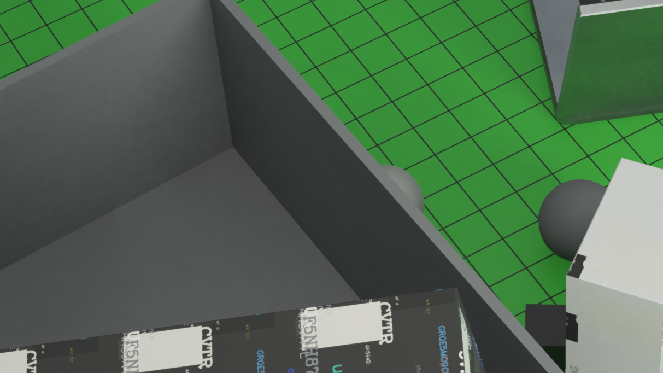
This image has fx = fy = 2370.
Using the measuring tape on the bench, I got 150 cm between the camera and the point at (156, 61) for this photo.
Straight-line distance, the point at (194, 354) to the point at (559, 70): 53 cm.
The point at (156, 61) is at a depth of 150 cm.
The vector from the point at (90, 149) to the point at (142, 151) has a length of 4 cm.
